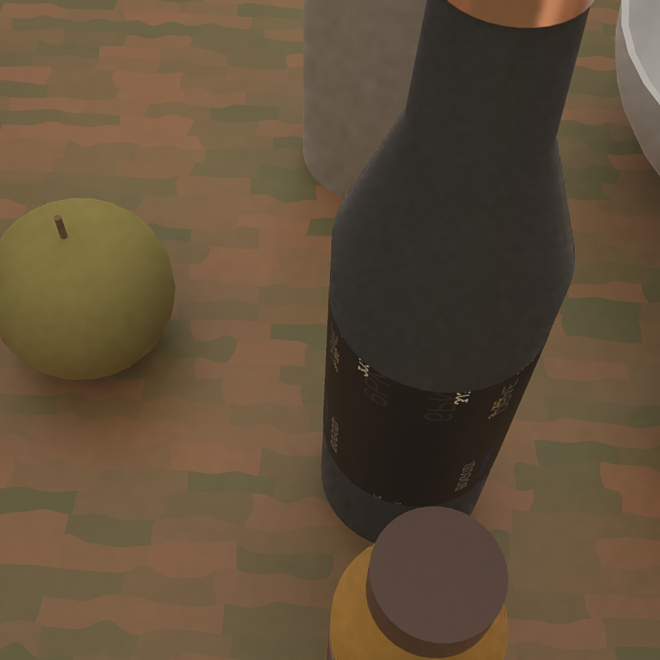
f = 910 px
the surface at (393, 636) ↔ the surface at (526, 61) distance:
12.1 cm
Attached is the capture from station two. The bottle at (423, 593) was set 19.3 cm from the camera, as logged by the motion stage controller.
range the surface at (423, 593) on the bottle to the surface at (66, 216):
19.7 cm
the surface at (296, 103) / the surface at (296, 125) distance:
1.4 cm
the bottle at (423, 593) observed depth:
19.3 cm
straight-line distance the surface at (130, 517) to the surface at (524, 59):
23 cm
